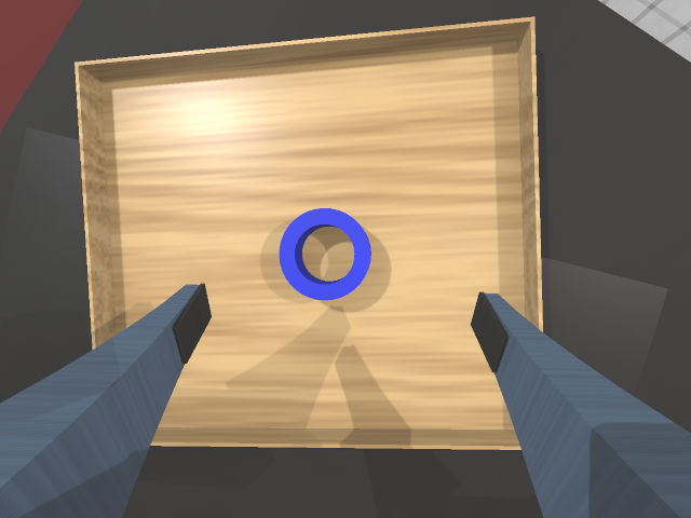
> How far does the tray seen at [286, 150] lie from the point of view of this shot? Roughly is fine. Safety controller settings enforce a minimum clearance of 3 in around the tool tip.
8 in.
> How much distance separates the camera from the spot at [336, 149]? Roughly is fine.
8 in.
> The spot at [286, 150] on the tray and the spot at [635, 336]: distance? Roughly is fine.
9 in.
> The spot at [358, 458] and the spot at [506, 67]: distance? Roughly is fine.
9 in.
